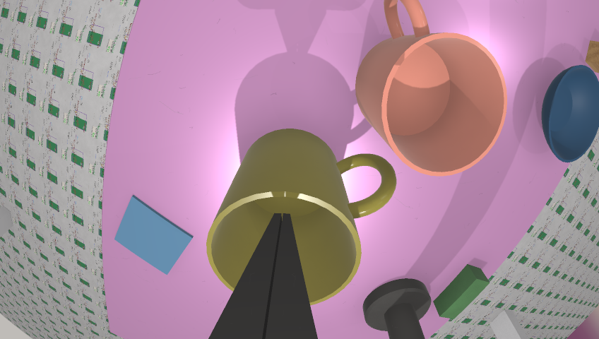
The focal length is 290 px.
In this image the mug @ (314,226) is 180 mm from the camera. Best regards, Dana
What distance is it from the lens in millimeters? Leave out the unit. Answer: 180
